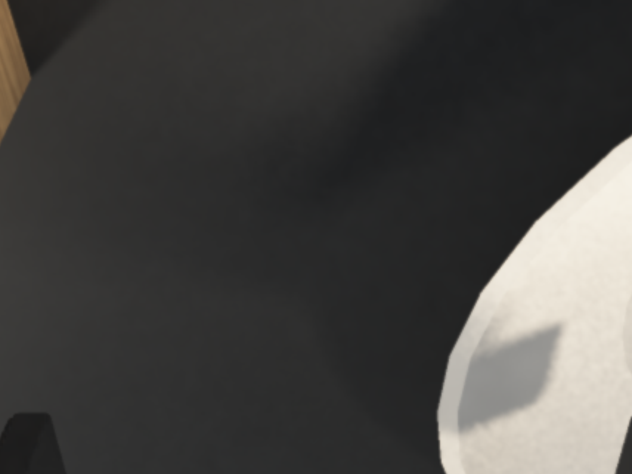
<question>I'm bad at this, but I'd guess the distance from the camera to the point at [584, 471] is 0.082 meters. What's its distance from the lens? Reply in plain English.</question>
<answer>The distance between the lens and the point at [584, 471] is 0.159 meters.</answer>
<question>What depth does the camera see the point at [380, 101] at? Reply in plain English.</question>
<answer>The camera is separated from the point at [380, 101] by 0.118 meters.</answer>
